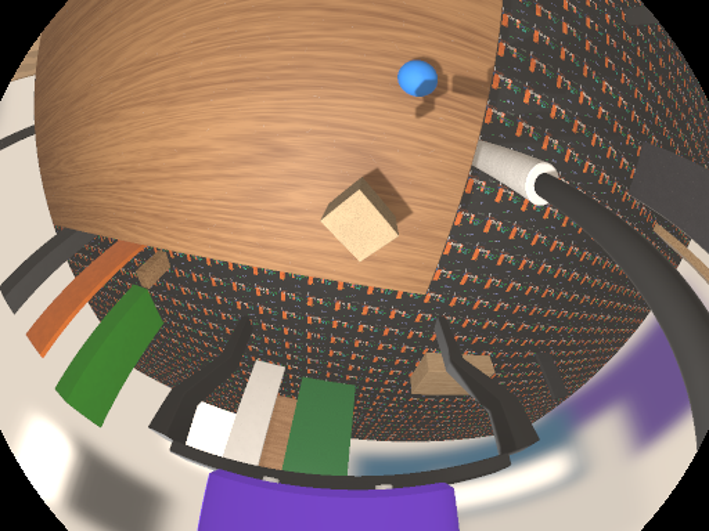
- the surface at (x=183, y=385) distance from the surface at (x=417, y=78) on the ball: 39.6 cm
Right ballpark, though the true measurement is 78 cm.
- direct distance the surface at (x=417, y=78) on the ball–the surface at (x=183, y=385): 78 cm
